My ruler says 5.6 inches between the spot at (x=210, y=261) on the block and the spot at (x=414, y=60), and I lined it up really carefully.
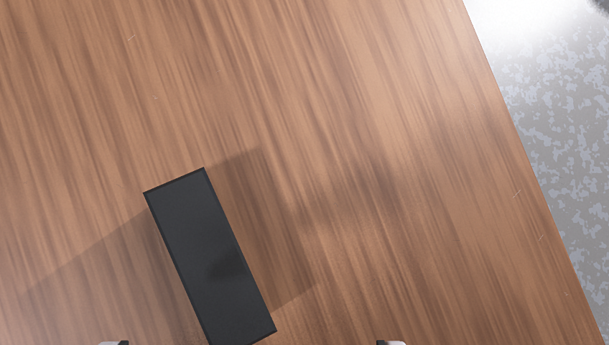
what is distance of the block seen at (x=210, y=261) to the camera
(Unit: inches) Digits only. 6.1
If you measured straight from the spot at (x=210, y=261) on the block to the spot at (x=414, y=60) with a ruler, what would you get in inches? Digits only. 5.6
